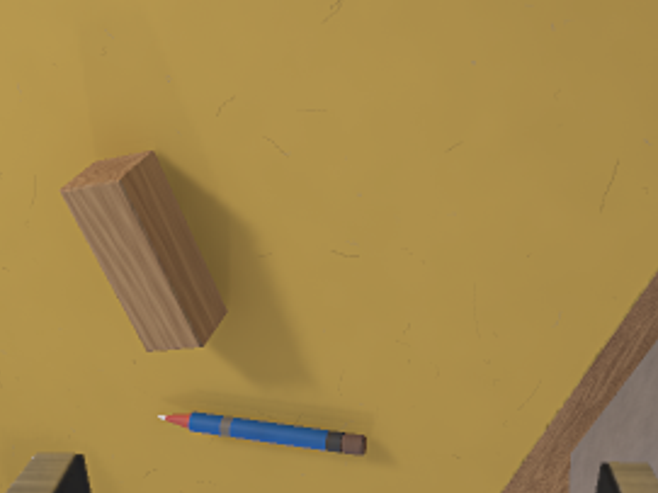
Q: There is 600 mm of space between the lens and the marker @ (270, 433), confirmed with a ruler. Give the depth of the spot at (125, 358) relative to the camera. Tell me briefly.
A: The camera is 624 mm from the spot at (125, 358).
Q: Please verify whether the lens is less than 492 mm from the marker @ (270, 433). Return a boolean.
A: False
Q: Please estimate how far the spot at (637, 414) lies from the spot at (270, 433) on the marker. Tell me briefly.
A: I get 1241 mm.
